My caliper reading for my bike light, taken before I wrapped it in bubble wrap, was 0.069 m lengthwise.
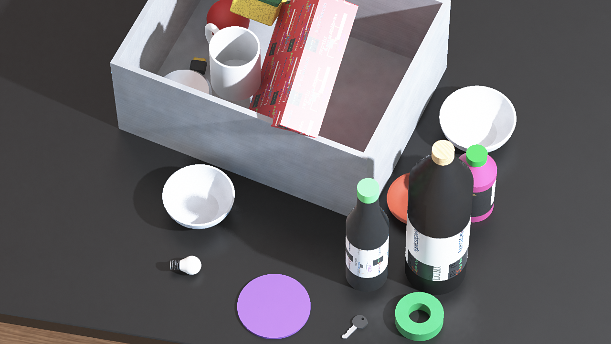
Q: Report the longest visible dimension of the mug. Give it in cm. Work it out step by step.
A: Distance ≈ 358.1 cm
Endpoints: (231, 26), (239, 100)
Size in the image = sqrt((239 - 231)^2 + (100 - 26)^2) = 74 px
Focal length ≈ 2500 px
True size = distance * size in the image / focal length = 358.1 * 74 / 2500 = 10.6 cm
